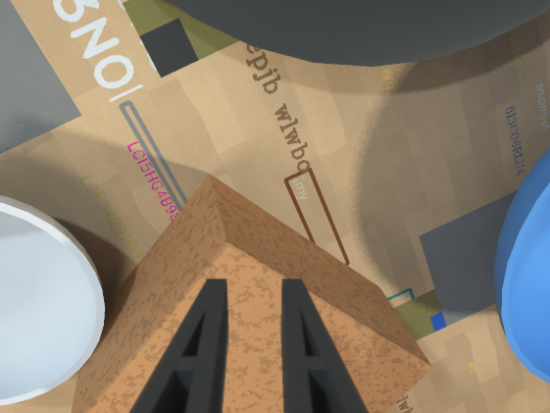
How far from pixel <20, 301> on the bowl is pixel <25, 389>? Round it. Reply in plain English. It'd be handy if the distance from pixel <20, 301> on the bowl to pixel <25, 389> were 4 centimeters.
I get 3 centimeters.
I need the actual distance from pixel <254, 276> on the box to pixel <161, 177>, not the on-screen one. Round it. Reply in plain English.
Roughly 6 centimeters in a straight line.
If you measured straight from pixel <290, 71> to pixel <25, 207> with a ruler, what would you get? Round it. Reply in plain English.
Roughly 11 centimeters in a straight line.
